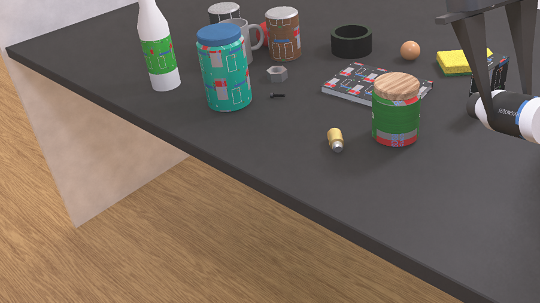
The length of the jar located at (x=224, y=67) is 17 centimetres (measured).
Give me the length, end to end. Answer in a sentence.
The span of the jar located at (x=224, y=67) along its longest direction is 17 centimetres.

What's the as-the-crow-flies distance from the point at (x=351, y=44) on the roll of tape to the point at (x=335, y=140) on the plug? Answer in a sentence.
Going straight from the point at (x=351, y=44) on the roll of tape to the point at (x=335, y=140) on the plug covers 35.1 centimetres.

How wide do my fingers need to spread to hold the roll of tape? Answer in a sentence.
The roll of tape has a width of 9.3 centimetres.

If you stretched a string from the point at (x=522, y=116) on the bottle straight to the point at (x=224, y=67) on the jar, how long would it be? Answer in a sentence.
Taking depth into account, the point at (x=522, y=116) on the bottle and the point at (x=224, y=67) on the jar are 56.3 centimetres apart.

